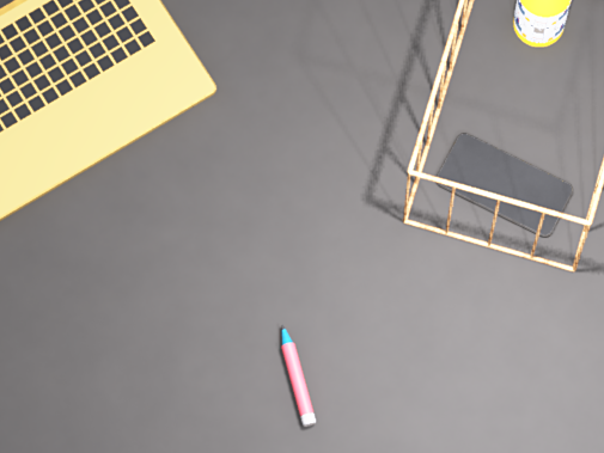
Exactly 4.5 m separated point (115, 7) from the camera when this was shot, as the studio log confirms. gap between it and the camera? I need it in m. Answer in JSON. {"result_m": 4.5}
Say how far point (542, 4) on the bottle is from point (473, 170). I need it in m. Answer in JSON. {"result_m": 0.3}
